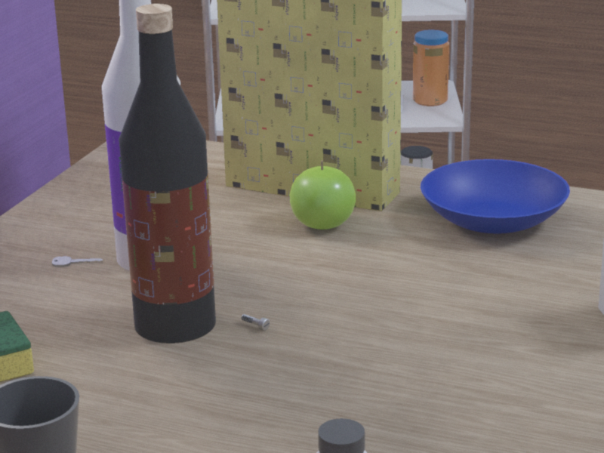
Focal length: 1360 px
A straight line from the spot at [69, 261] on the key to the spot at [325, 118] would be 31.6 centimetres long.
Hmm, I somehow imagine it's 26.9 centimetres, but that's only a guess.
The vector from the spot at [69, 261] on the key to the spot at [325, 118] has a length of 31.6 centimetres.
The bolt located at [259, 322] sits 125.1 centimetres from the camera.
